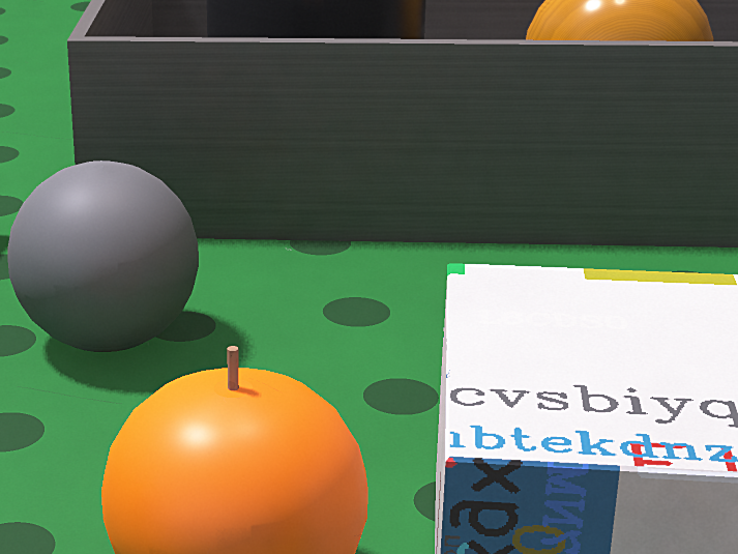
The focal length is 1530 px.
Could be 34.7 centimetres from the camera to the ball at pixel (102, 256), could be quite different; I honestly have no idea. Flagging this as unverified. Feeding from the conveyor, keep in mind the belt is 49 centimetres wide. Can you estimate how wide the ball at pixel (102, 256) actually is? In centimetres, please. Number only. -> 5.8
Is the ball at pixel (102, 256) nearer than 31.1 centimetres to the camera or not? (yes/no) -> no
